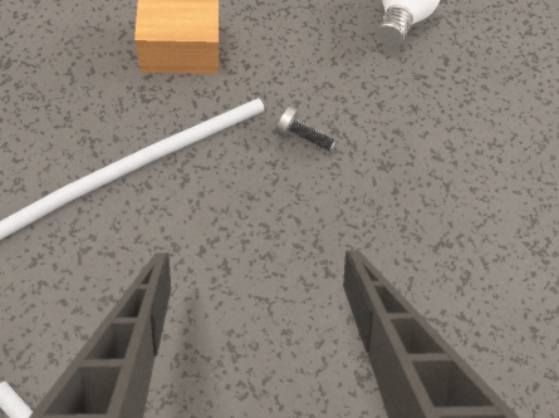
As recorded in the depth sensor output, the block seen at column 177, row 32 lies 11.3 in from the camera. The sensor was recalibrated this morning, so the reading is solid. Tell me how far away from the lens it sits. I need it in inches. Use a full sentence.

The range from the camera to the block seen at column 177, row 32 is 11.3 in.

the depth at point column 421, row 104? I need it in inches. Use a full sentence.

Relative to the camera, point column 421, row 104 sits at a depth of 12.4 in.

